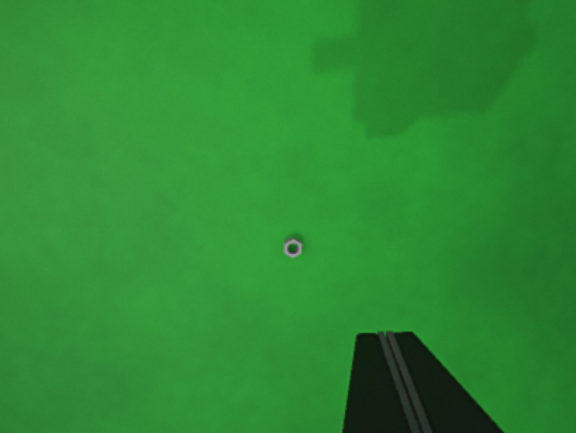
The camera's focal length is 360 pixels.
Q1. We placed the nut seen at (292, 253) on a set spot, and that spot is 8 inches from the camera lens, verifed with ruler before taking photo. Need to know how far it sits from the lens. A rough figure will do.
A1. 8 inches

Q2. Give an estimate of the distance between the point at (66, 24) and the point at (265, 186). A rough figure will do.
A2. around 5 inches

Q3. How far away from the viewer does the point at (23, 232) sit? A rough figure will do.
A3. around 7 inches

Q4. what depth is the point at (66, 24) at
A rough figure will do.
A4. around 6 inches

